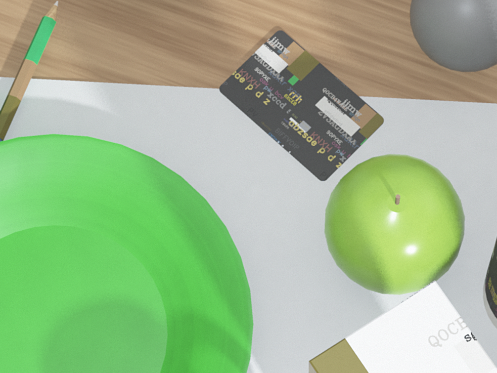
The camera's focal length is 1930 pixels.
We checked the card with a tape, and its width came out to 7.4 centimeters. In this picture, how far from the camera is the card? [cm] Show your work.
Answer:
Actual size = 7.4 cm (given)
Edges: (272, 137), (330, 72)
Apparent size = sqrt((330 - 272)**2 + (137 - 72)**2) = 87 px
Distance from the camera = focal length * actual size / apparent size = 1930 * 7.4 / 87 = 164.2 cm
